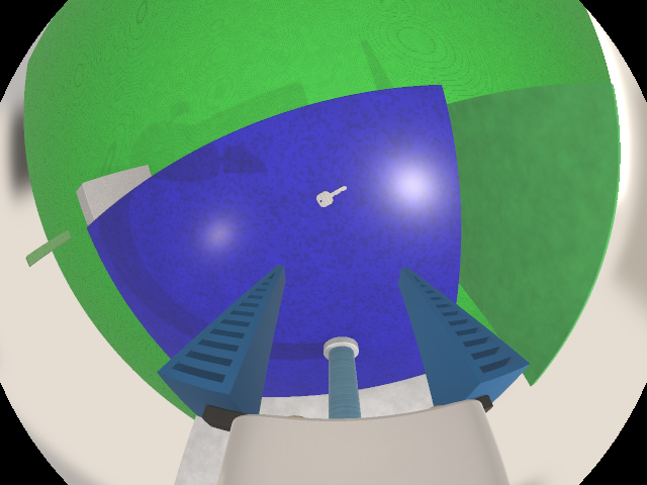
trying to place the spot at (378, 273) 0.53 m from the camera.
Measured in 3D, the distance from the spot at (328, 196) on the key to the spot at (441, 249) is 0.251 m.
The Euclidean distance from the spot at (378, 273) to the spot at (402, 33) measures 1.444 m.
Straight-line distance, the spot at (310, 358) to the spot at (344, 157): 0.504 m.
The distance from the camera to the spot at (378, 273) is 0.424 m.
